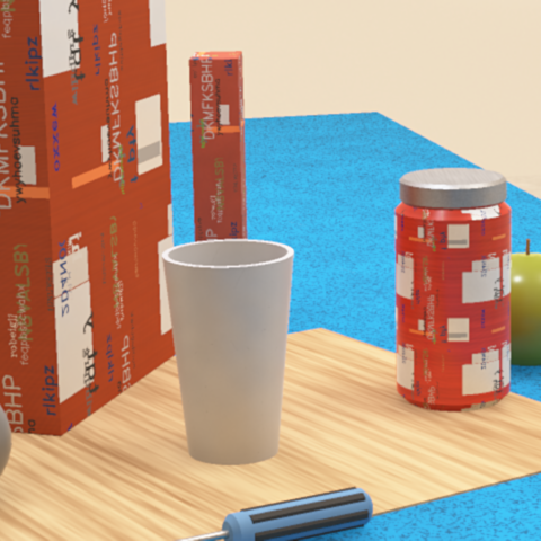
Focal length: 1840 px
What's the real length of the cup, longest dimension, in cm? 13
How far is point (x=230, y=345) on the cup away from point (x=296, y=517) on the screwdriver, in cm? 13
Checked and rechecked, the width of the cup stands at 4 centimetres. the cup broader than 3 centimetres Yes.
